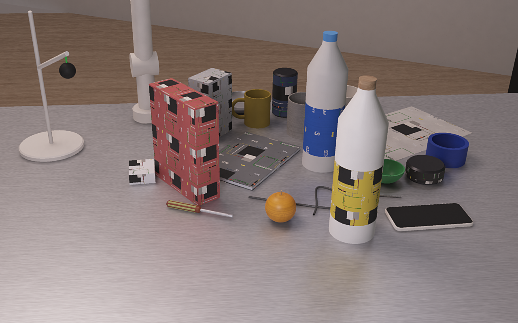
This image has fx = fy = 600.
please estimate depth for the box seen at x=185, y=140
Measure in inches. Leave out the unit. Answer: 46.8
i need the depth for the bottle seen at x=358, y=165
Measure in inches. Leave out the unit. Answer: 41.3
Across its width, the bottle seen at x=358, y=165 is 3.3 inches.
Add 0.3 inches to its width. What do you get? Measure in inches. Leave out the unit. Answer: 3.6
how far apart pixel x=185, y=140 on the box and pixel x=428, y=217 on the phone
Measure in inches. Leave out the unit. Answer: 19.6
